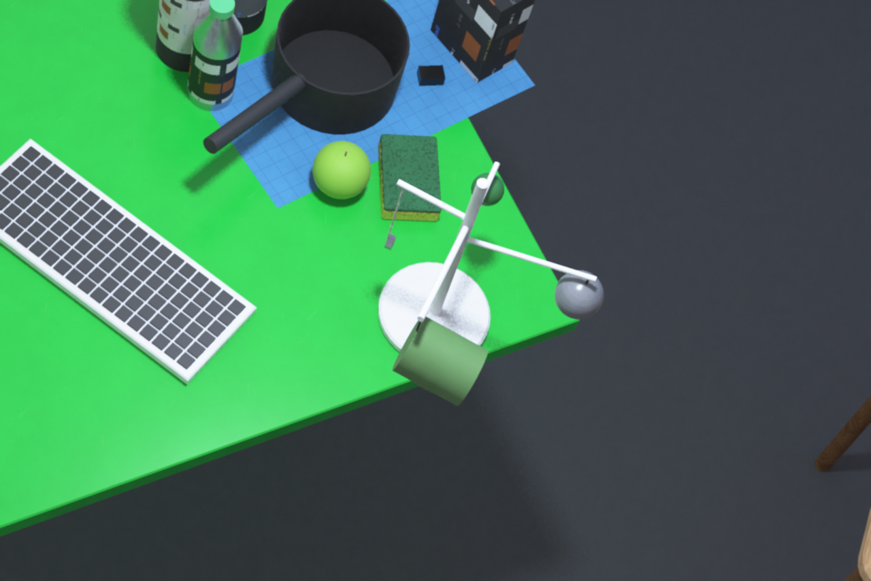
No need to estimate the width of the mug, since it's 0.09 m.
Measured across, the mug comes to 0.09 m.
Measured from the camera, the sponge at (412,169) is 2.52 m away.
